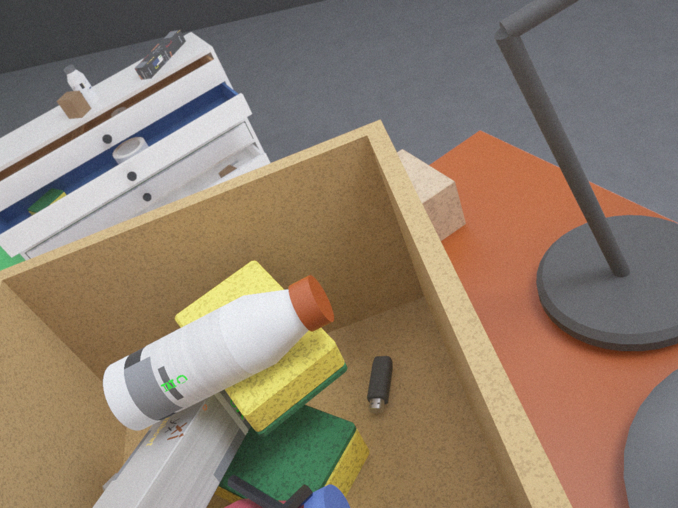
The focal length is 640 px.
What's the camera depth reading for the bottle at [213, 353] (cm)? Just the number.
36
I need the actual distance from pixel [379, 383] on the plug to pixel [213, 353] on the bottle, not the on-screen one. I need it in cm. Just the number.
16
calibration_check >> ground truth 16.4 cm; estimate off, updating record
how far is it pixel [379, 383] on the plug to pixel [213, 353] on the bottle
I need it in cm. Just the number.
16.4
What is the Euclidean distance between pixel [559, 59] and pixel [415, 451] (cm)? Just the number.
196.9
